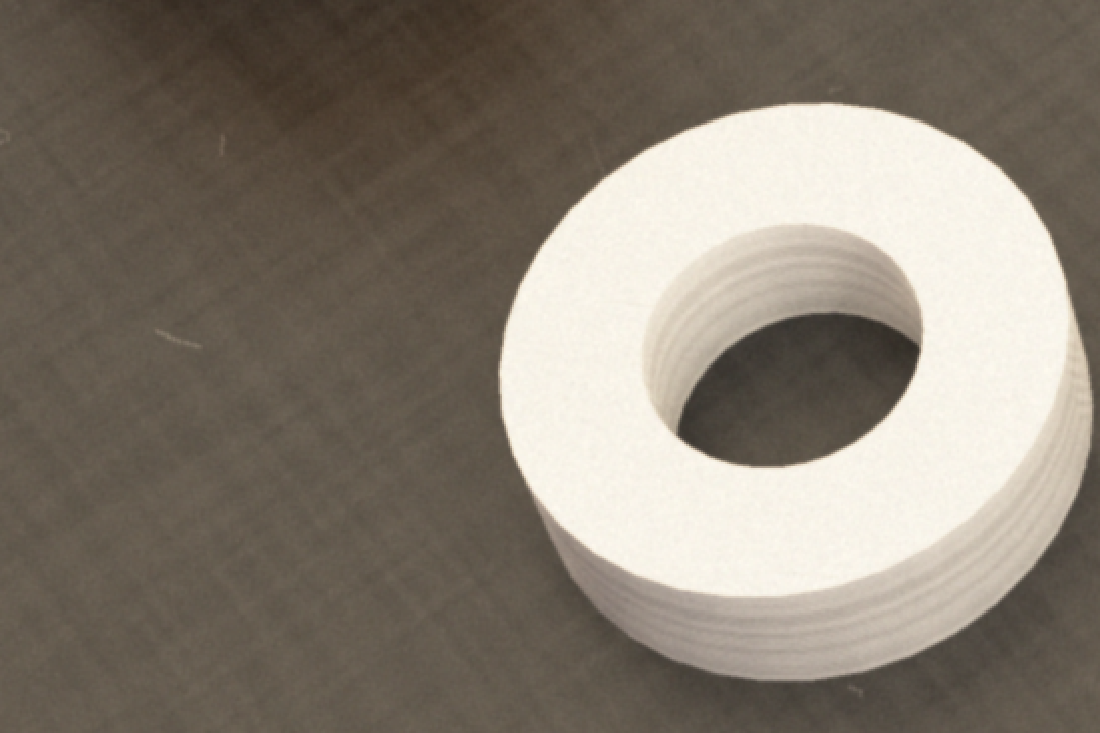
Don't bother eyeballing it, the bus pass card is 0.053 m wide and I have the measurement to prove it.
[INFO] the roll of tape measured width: 0.063 m
